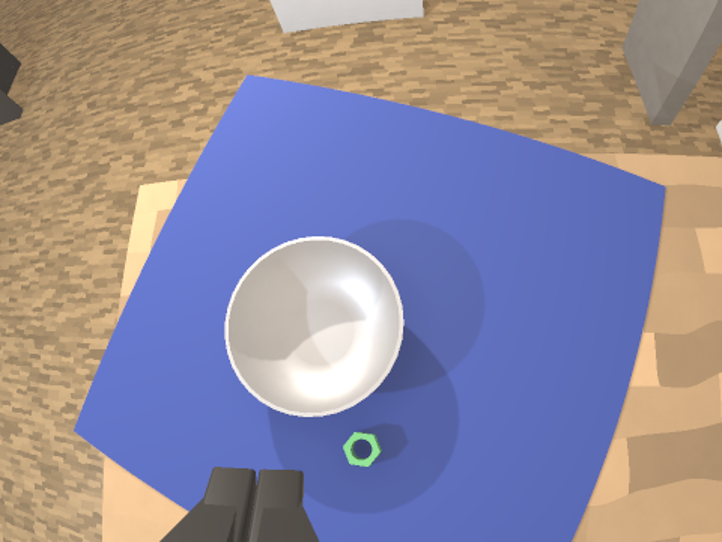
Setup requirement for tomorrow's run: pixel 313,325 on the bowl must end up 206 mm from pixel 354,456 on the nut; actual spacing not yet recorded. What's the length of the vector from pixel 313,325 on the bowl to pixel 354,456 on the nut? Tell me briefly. 114 mm
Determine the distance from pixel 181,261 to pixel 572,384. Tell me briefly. About 373 mm apart.
